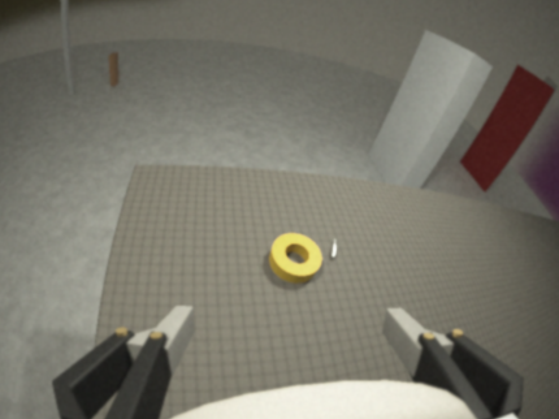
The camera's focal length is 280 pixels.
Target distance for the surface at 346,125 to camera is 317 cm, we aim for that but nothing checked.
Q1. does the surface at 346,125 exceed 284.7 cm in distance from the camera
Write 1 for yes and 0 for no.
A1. 0

